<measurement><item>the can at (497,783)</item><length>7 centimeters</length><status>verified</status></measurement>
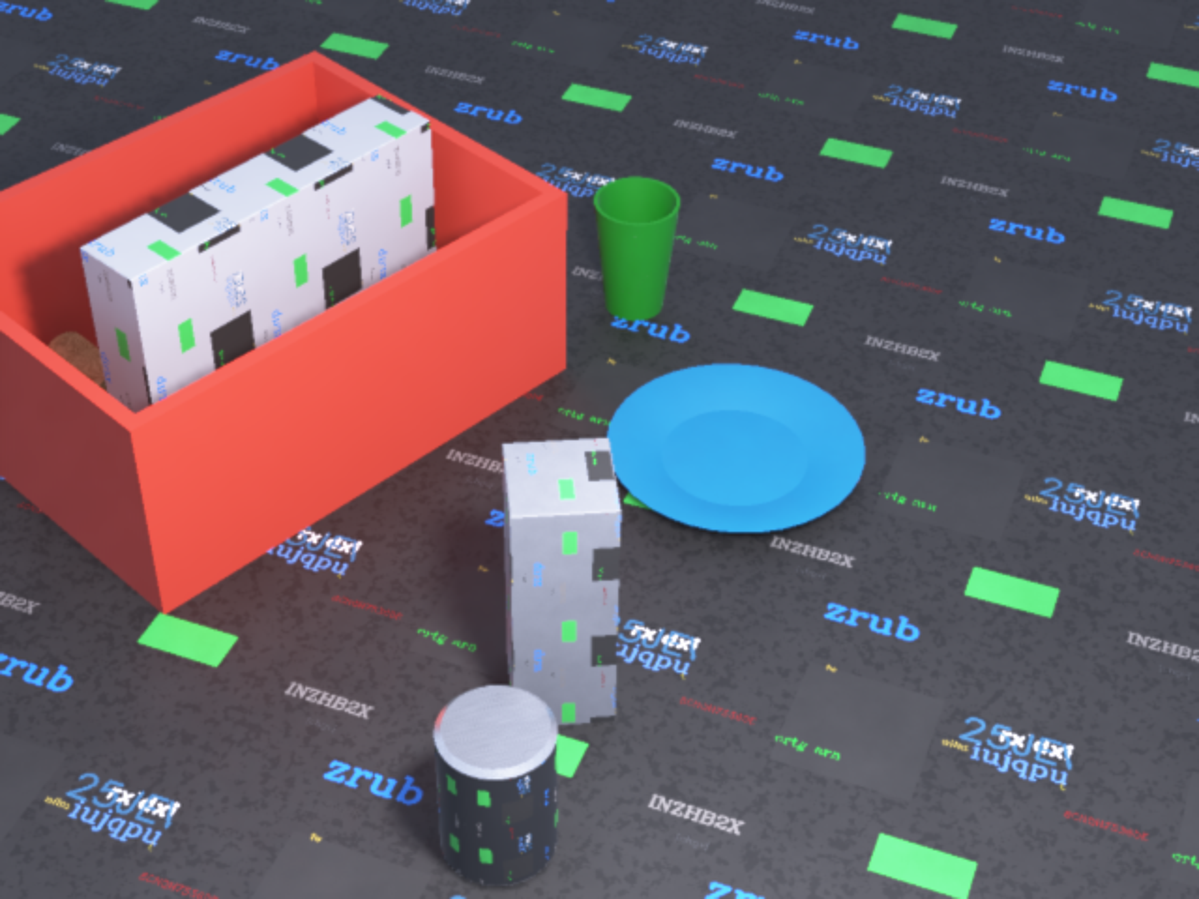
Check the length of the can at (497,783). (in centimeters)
7 cm
